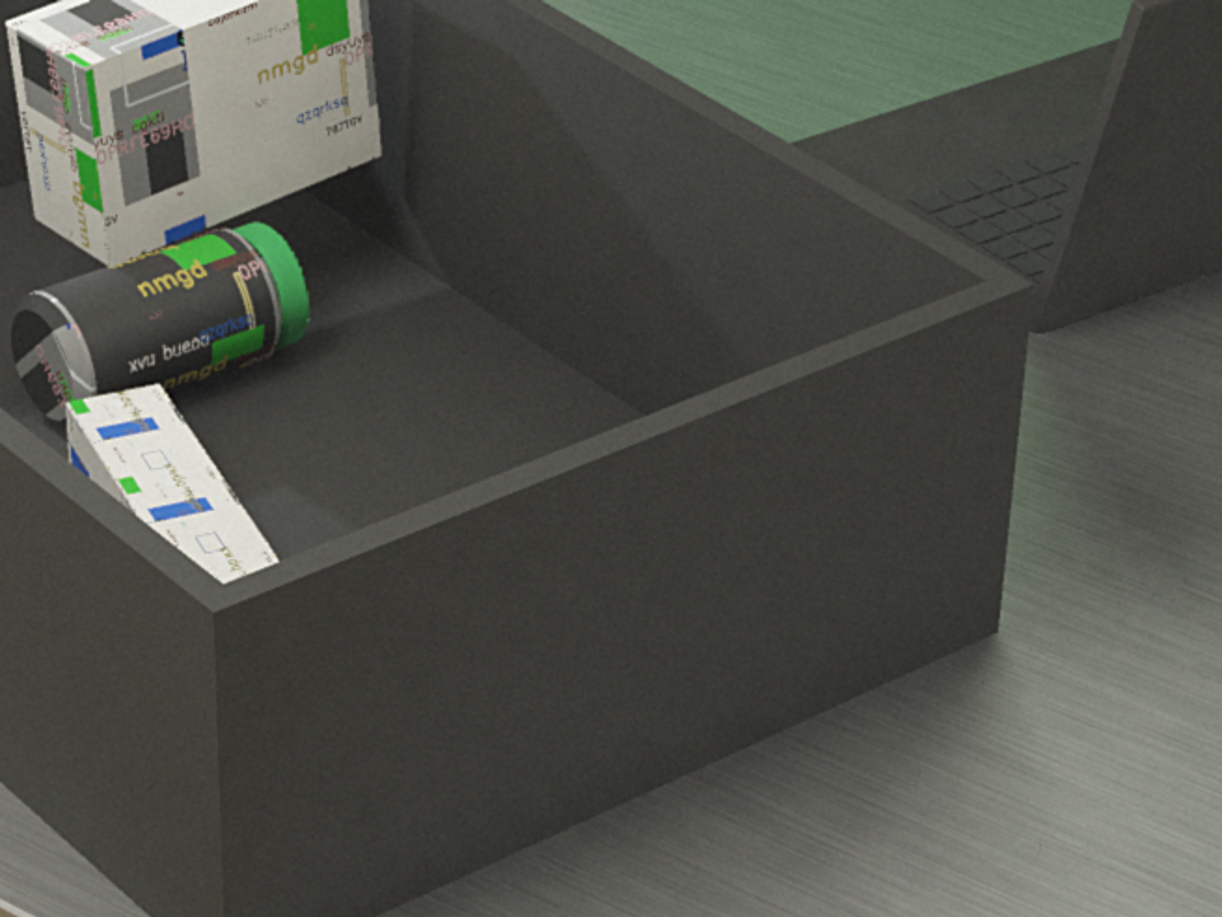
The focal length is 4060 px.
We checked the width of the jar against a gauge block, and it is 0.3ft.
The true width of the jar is 0.3ft.
